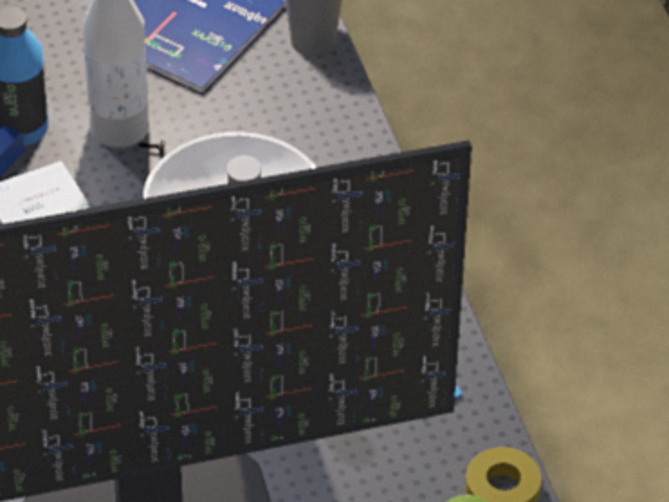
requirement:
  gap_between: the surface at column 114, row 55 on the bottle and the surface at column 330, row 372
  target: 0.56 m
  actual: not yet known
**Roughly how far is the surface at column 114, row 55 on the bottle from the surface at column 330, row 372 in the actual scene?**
It comes to 0.51 m.

